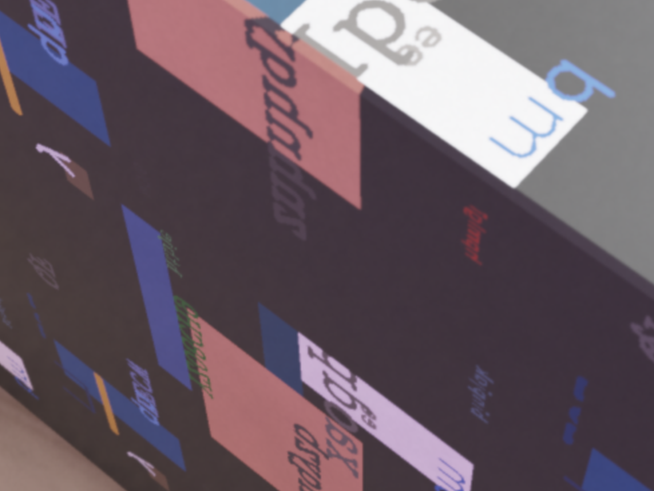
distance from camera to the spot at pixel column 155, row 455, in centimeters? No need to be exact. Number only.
31

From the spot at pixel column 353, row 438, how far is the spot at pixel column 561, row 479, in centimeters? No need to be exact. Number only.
4

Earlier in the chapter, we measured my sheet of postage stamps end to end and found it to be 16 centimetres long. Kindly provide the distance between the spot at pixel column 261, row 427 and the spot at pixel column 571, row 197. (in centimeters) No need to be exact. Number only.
11

